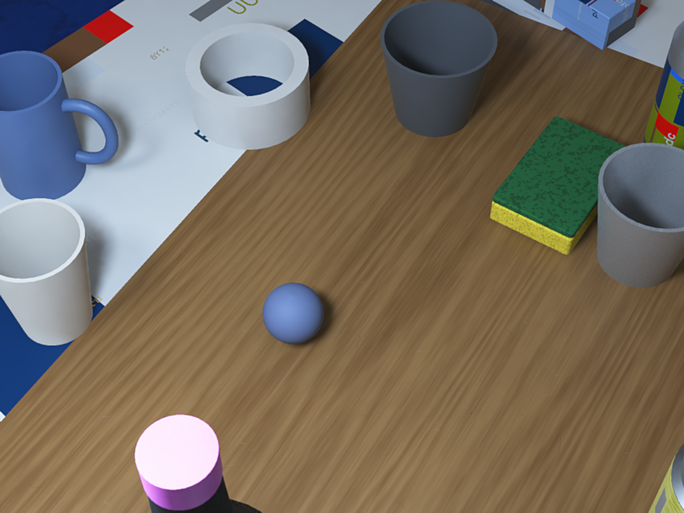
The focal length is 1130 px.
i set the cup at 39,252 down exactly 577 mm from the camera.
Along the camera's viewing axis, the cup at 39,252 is 577 mm out.
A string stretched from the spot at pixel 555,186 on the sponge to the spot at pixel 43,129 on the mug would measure 277 mm.
